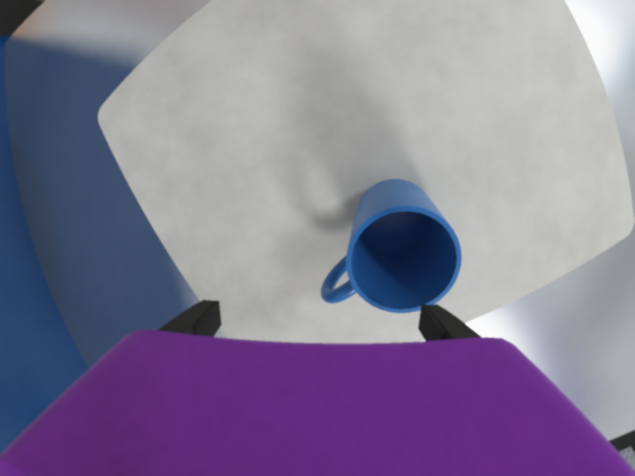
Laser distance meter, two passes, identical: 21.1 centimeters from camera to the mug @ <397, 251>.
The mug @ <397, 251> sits 21.1 centimeters from the camera.
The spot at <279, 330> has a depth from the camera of 25.7 centimeters.
